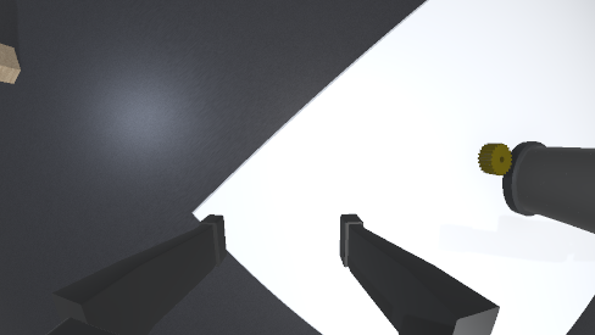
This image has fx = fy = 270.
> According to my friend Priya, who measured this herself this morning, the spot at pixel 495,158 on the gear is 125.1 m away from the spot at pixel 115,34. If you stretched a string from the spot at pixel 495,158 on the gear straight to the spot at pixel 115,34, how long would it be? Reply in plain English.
I think there's been a mix-up: it looks like 125.1 cm, not 125.1 m.
